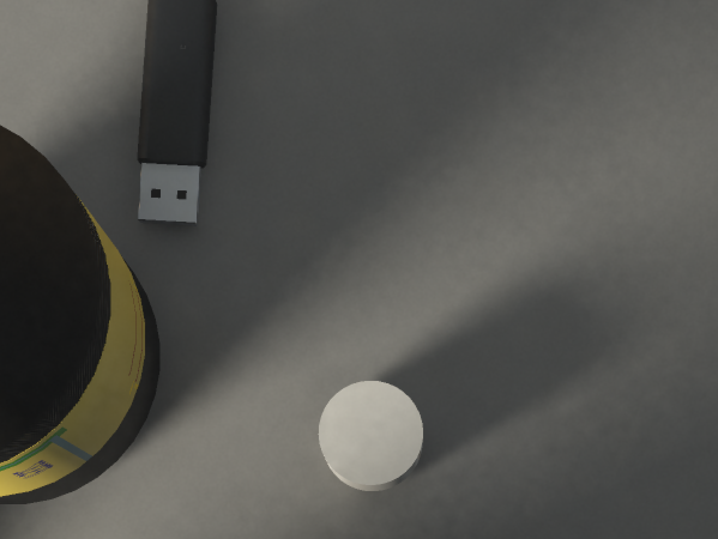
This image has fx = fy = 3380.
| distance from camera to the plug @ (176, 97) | 684 mm |
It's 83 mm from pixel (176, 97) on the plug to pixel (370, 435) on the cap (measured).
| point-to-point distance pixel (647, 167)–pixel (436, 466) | 75 mm |
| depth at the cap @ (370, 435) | 660 mm |
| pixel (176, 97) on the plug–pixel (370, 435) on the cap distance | 83 mm |
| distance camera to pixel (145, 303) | 669 mm |
